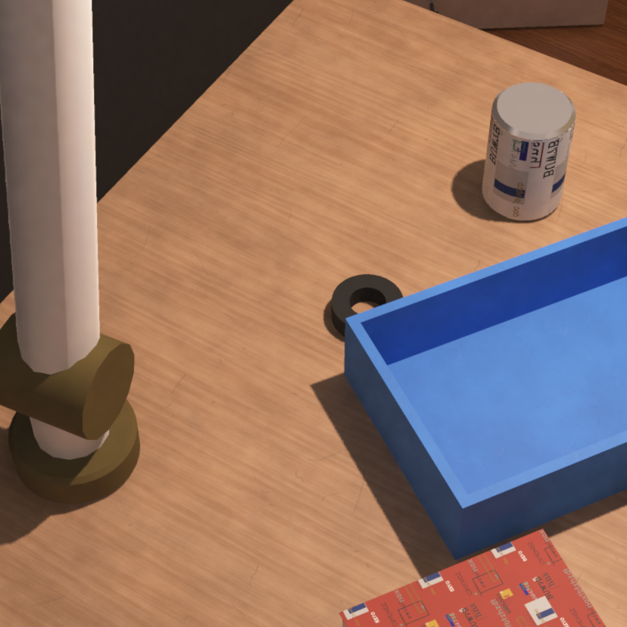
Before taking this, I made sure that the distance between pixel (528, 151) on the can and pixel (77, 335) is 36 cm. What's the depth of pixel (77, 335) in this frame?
around 86.7 cm

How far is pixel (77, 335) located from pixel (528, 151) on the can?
36 cm

